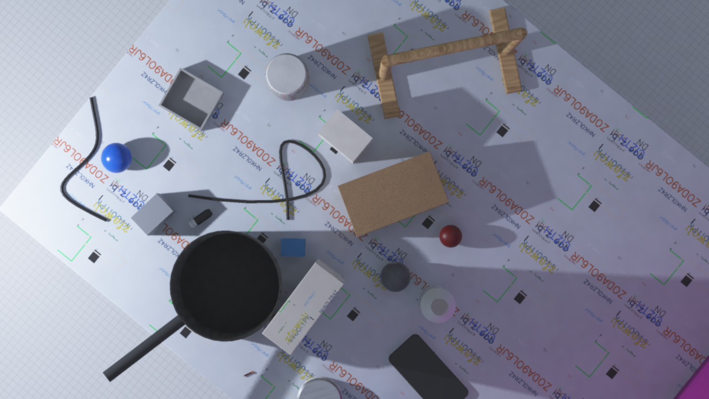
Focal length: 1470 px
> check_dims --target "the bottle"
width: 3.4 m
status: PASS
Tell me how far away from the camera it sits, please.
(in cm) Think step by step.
3.4 m can't be right, so I'll go by the picture.
Actual size ≈ 7.0 cm
Opposite edges: (423, 290), (450, 317)
Apparent size = √((450 − 423)² + (317 − 290)²) = 38 px
Distance from the camera = focal length × actual size ÷ apparent size = 1470 × 7.0 ÷ 38 = 270.8 cm
